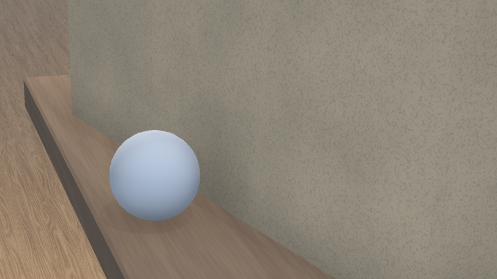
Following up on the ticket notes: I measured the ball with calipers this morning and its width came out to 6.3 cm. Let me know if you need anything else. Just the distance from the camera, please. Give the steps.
Physical span = 6.3 cm, as given
Edges: (109, 175), (199, 175)
Span in the image = 199 - 109 = 90 px
Focal length ~ 990 px
Depth = focal length * physical span / span in the image = 990 * 6.3 / 90 = 69.3 cm
